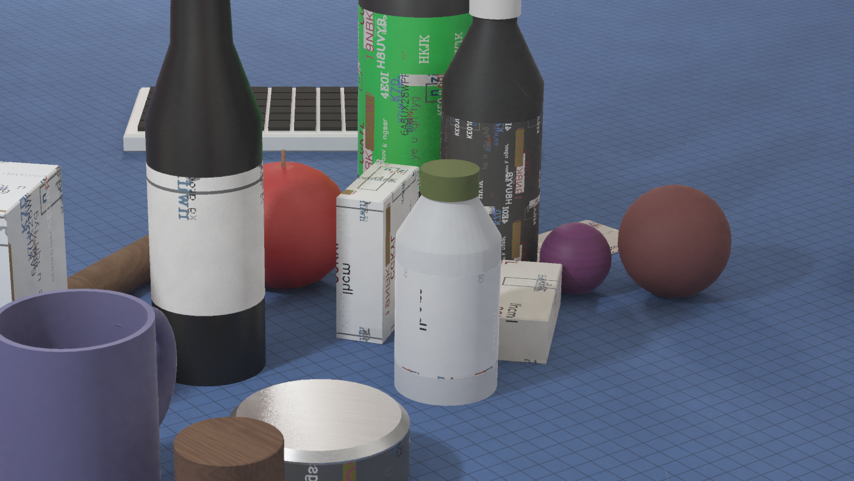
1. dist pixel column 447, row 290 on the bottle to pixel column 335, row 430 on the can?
Roughly 4.6 in.
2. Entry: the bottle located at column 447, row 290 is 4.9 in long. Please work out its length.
4.9 in.
